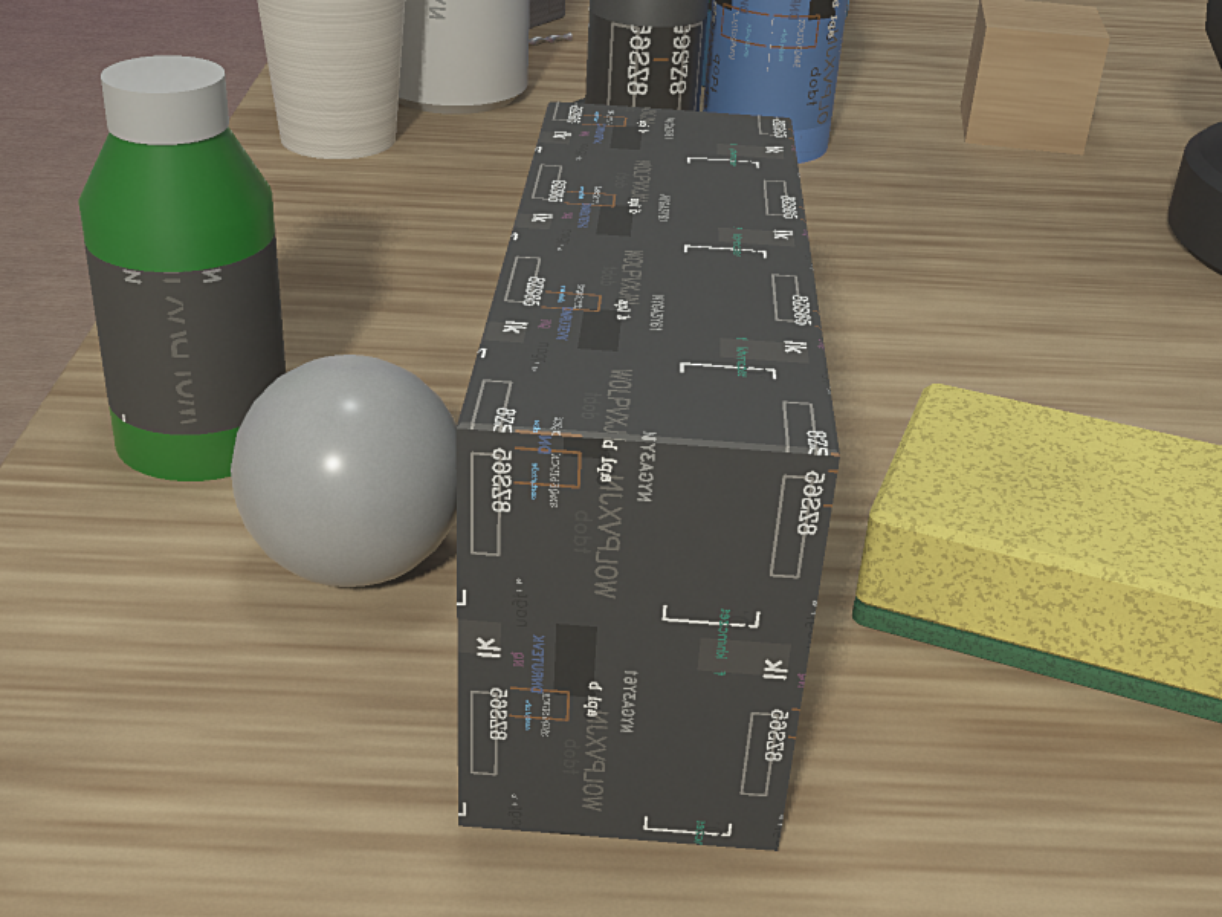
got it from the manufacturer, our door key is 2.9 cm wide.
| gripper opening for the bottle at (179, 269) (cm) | 4.8 |
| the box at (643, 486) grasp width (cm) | 6.5 |
